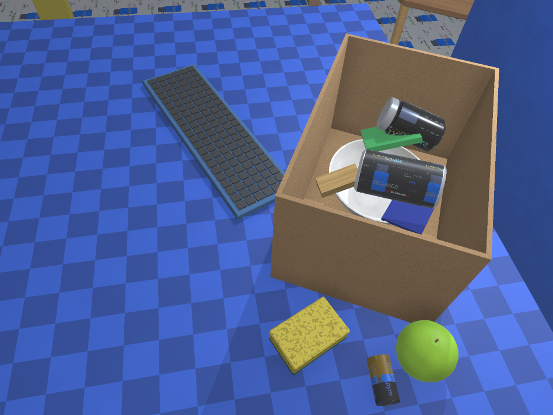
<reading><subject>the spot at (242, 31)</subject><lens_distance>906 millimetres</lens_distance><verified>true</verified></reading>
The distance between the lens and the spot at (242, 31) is 906 millimetres.
